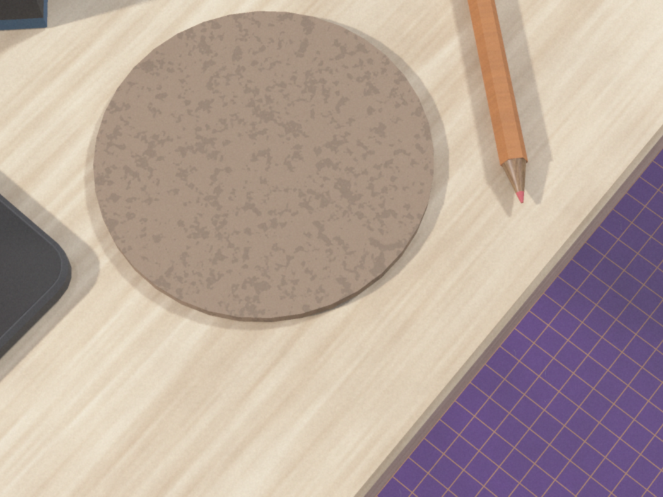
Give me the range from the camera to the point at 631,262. Roughly 50.6 in from the viewpoint.
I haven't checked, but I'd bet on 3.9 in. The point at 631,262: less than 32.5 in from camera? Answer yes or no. No.
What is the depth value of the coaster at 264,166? 15.2 in.
